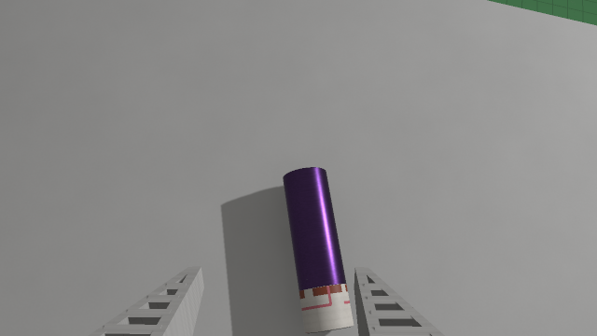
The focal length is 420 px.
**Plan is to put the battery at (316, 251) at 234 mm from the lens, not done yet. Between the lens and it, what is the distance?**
180 mm

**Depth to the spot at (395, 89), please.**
235 mm

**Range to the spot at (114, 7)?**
240 mm

